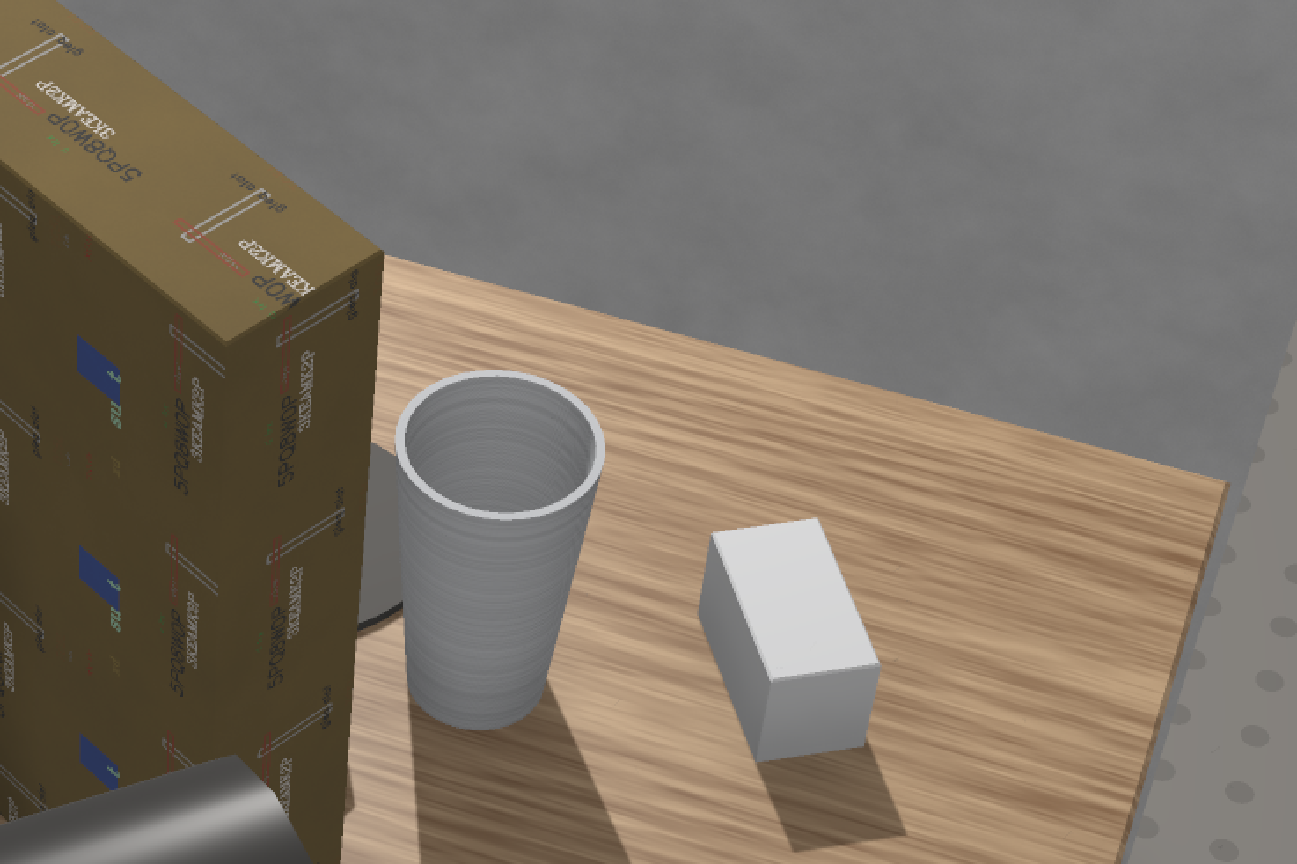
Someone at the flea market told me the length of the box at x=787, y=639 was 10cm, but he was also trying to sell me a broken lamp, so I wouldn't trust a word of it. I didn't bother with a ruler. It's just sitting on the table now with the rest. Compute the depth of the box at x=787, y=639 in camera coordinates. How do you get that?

Real size ≈ 8.0 cm
Edges: (745, 528), (832, 751)
Apparent size = √((832 - 745)² + (751 - 528)²) = 239 px
Focal length ≈ 3950 px
Distance from the camera = focal length × real size / apparent size = 3950 × 8.0 / 239 = 132.2 cm
